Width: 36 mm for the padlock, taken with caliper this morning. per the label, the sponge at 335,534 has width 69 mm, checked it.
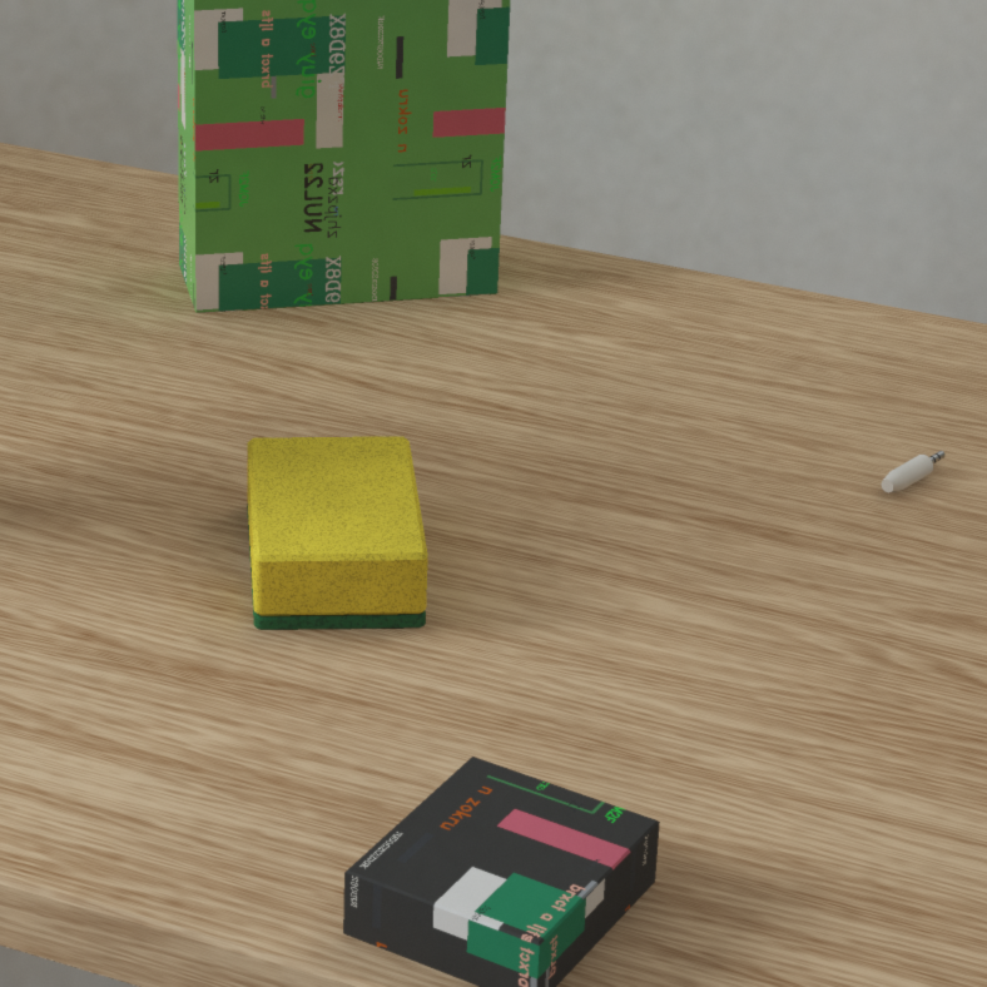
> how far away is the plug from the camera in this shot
1320 mm
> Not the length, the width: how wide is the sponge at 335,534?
69 mm
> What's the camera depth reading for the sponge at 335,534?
1217 mm
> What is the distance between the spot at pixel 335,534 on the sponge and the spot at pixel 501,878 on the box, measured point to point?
229 mm
